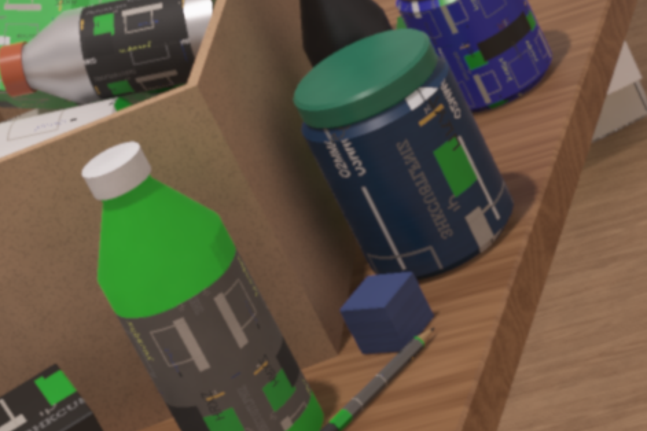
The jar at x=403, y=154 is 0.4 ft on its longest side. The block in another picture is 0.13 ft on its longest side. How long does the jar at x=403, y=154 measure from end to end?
0.4 ft

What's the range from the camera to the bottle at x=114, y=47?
Approximately 4 ft

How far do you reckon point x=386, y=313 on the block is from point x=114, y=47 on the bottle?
Approximately 0.7 ft

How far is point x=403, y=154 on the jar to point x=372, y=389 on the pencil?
Approximately 0.4 ft

